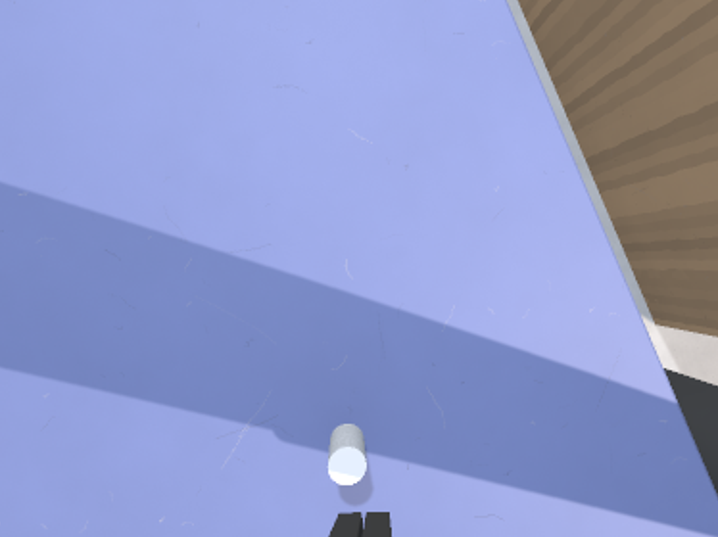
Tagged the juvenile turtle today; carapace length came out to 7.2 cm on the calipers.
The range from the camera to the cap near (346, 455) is 21.5 cm.
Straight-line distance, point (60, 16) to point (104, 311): 13.1 cm.
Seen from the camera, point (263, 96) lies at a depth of 24.4 cm.
